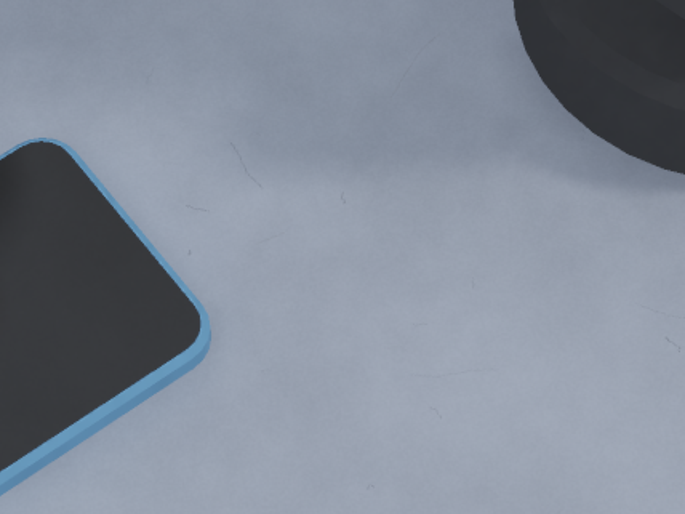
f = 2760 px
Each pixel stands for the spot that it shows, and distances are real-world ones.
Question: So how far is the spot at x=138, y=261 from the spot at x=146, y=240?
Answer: 0.6 cm

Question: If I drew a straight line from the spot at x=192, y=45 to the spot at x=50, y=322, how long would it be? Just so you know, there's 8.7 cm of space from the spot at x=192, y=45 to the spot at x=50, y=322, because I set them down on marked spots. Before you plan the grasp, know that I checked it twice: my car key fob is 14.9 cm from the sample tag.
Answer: 8.7 cm

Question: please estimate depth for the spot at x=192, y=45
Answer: 67.8 cm

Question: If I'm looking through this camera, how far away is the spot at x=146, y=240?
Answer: 64.3 cm

